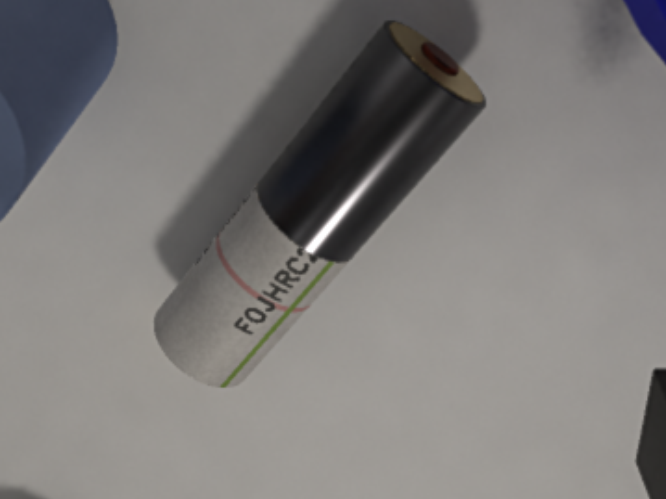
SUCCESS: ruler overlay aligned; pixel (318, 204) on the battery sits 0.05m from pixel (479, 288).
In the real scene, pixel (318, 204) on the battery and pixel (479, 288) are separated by 0.05m, point to point.
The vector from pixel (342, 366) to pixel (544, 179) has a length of 0.06m.
